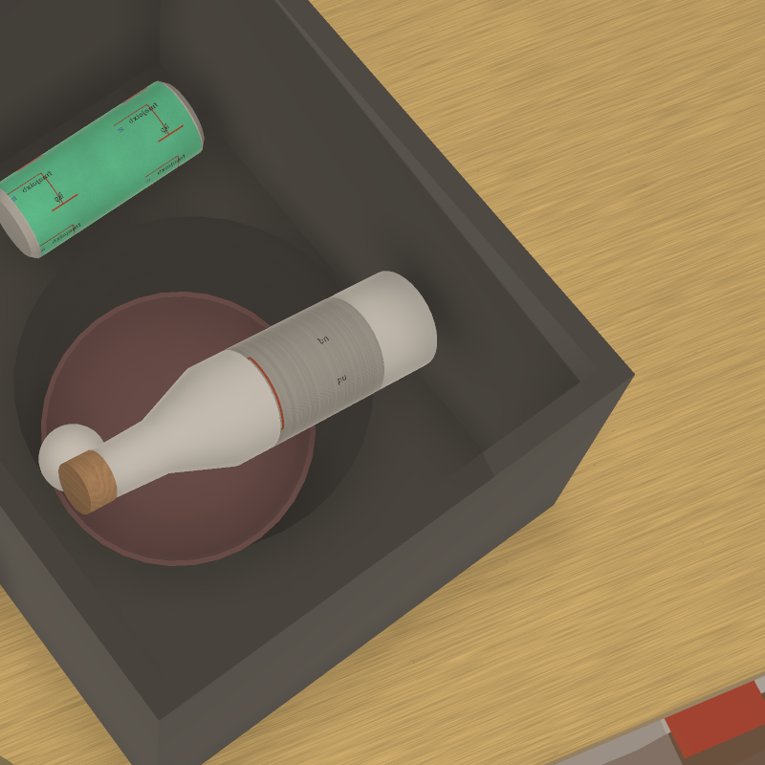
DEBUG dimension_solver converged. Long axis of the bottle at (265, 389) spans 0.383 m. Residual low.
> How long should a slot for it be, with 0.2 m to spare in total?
0.583 m.
